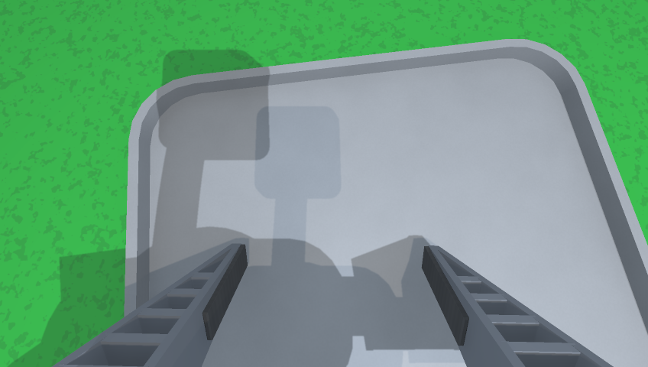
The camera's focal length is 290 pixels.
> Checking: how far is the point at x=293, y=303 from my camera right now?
Roughly 12.9 cm
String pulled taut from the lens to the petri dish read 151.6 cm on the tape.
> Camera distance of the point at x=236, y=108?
Roughly 15.2 cm
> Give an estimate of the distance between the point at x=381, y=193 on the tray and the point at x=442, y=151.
Roughly 3.9 cm
